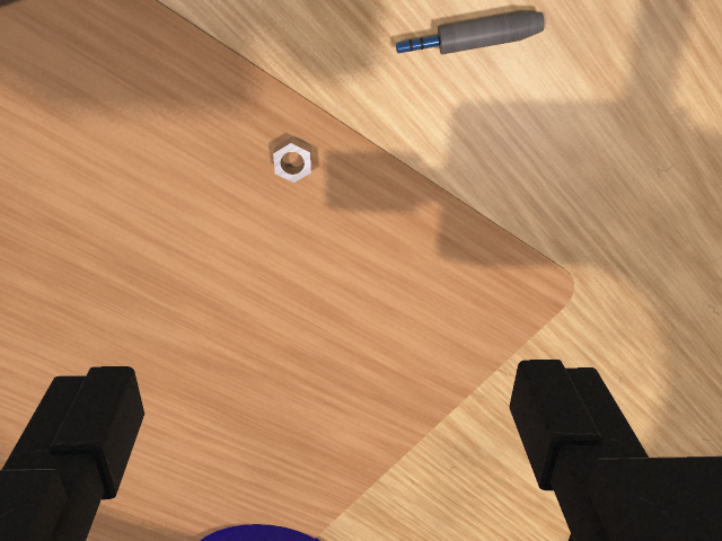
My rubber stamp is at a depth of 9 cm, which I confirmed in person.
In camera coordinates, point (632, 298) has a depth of 25.1 cm.
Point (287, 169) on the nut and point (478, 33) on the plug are 7.8 cm apart.
